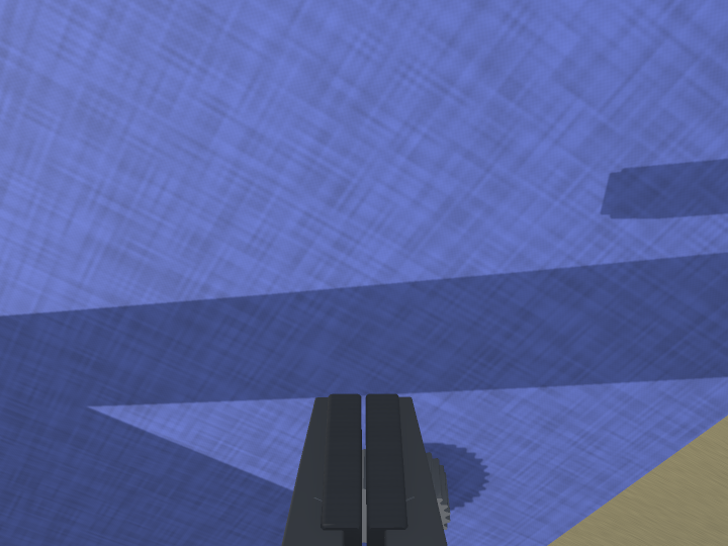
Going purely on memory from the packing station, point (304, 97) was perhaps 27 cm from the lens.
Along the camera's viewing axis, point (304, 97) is 19.4 cm out.
